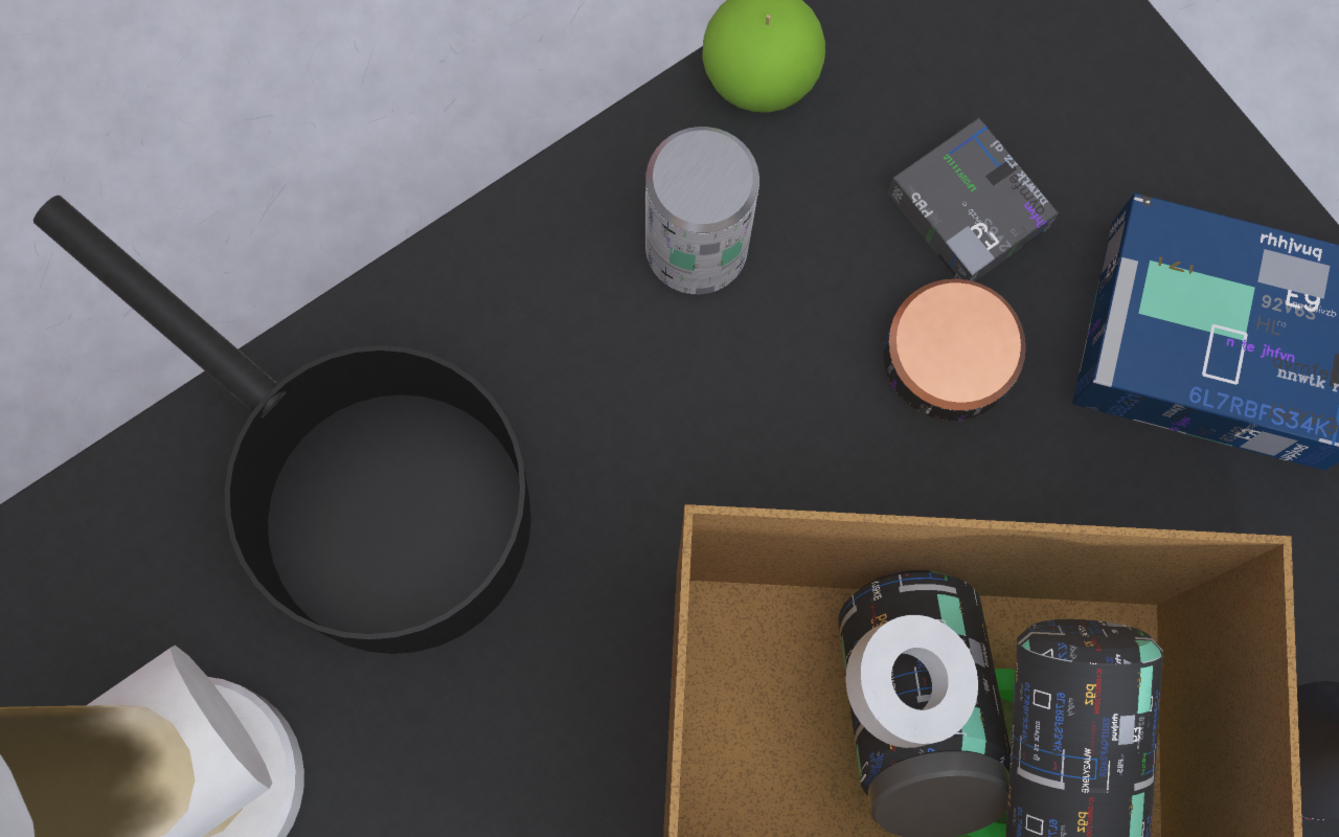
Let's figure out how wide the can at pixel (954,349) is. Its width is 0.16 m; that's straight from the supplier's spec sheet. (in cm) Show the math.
Real size ≈ 16.0 cm (as stated)
So the width is 16.0 cm.
